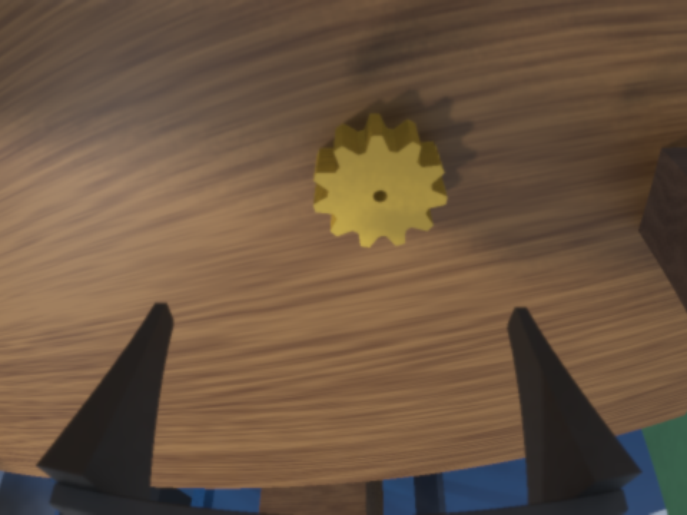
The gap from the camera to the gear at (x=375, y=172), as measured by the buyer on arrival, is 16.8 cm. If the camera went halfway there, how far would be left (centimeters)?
8.4
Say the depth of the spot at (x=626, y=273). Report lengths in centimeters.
22.7
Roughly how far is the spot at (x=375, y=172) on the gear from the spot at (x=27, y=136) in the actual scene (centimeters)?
15.8
